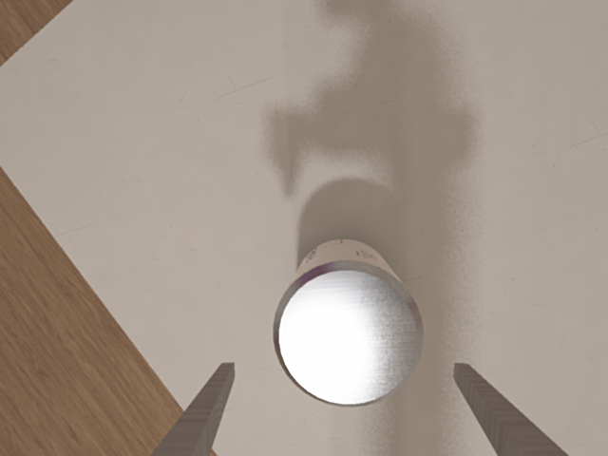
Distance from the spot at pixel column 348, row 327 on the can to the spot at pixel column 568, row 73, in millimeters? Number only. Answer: 243
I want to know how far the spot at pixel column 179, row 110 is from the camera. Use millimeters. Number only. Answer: 292
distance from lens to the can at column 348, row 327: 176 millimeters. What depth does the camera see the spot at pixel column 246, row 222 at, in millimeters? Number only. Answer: 286
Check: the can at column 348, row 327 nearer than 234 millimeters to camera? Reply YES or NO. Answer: YES
